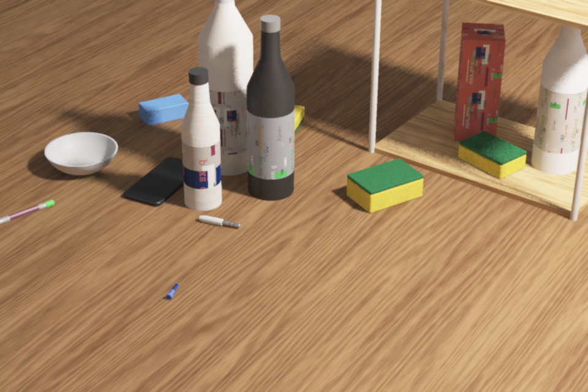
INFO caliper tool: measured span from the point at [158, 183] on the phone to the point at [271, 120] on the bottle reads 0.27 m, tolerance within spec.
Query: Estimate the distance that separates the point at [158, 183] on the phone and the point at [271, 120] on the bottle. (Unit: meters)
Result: 0.27
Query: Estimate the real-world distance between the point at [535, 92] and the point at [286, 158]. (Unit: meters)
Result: 0.71
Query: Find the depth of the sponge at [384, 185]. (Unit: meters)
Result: 2.26
